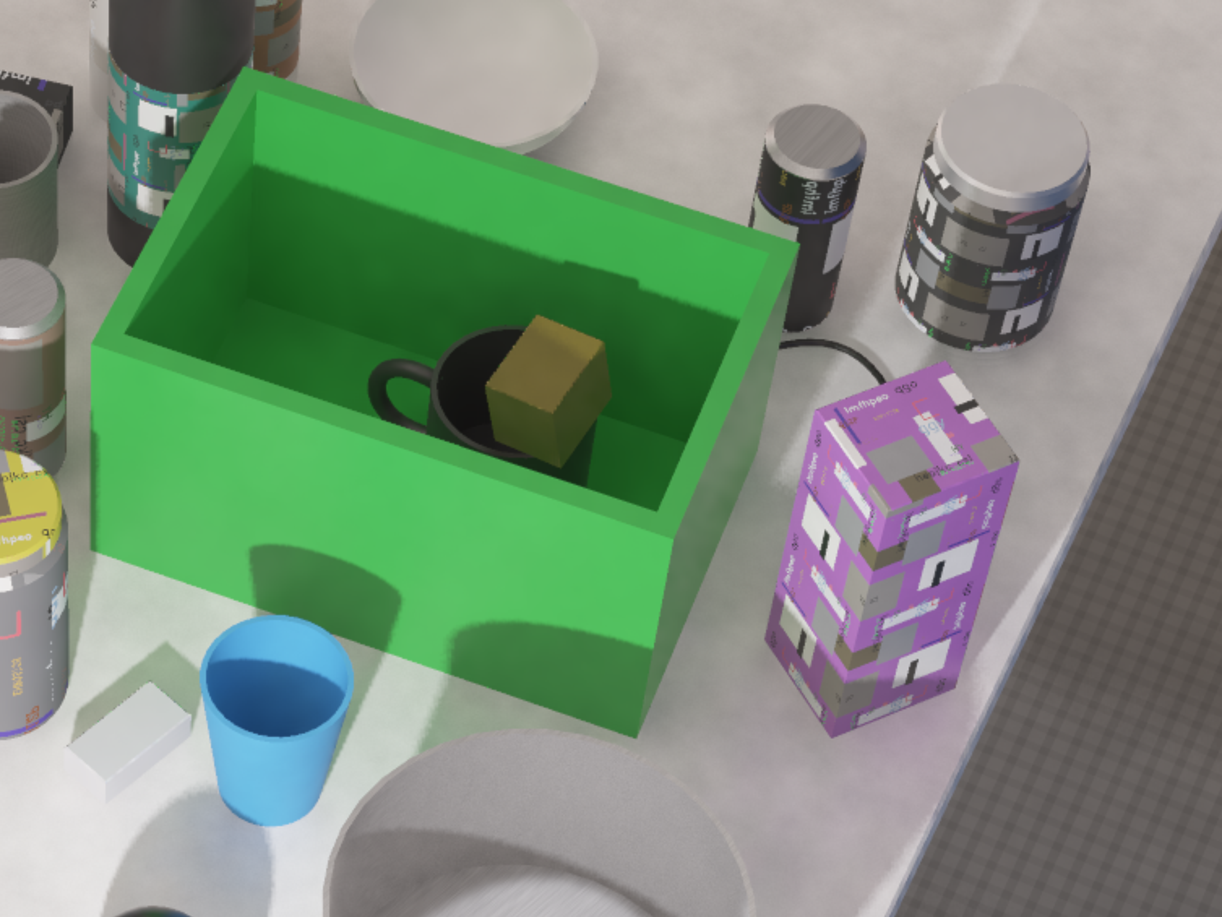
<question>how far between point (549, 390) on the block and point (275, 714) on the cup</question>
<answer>around 21 cm</answer>
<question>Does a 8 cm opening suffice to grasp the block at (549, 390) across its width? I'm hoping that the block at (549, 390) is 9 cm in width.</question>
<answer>yes</answer>
